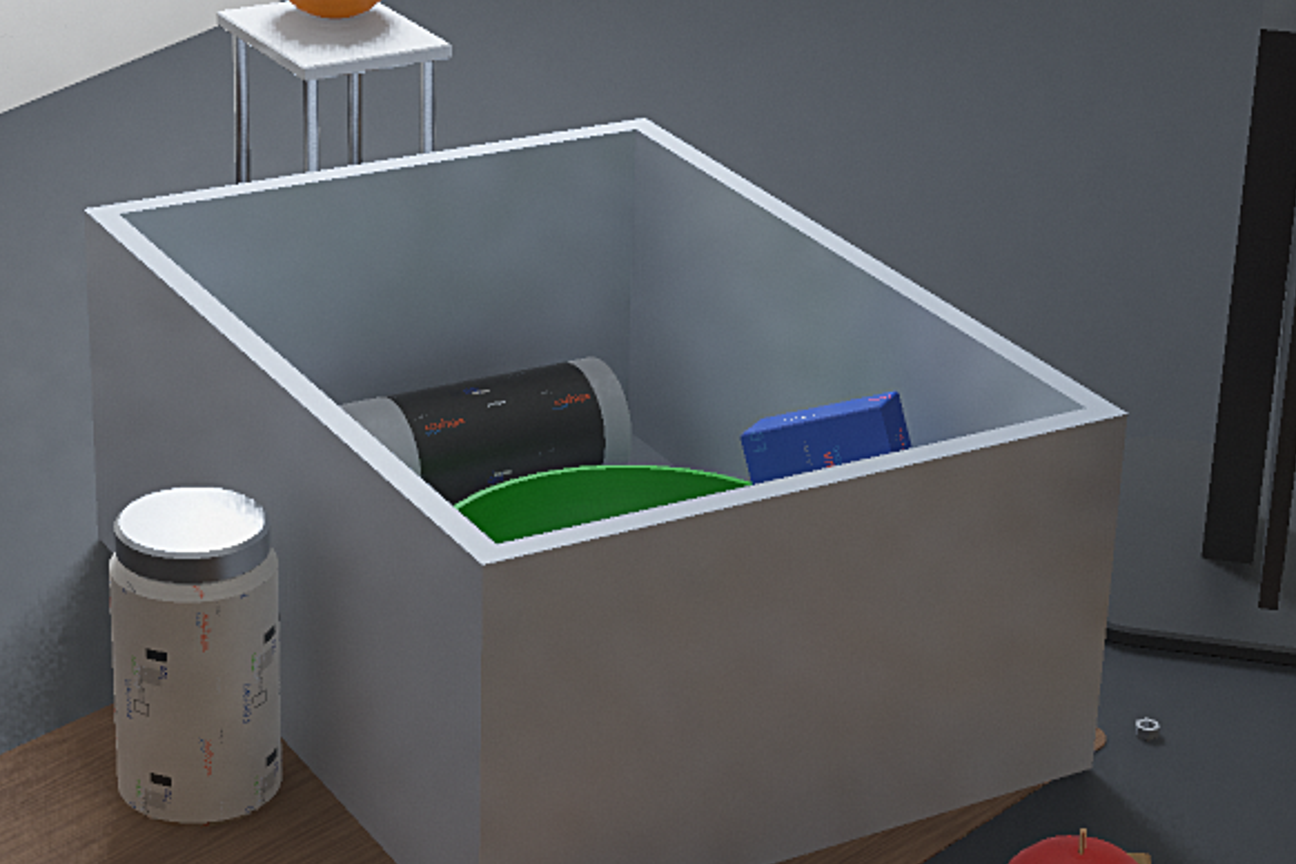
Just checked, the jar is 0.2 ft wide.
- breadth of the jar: 0.2 ft
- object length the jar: 0.4 ft
